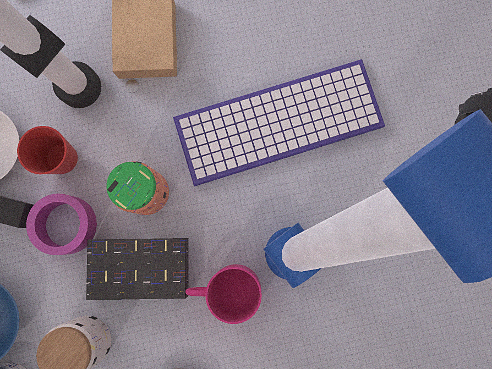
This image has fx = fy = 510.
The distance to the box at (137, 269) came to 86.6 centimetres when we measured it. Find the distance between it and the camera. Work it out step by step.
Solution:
Distance from the camera ≈ 86.6 cm (given)
There's nothing to calculate: the depth is 86.6 cm.
